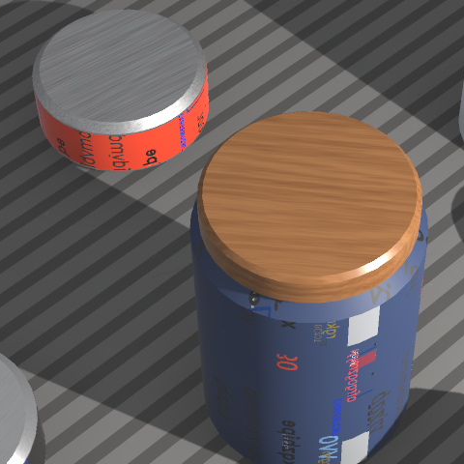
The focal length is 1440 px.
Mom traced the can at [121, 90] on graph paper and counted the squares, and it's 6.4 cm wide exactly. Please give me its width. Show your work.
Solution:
Physical size = 6.4 cm (given)
No estimate is needed, so the answer is 6.4 cm.
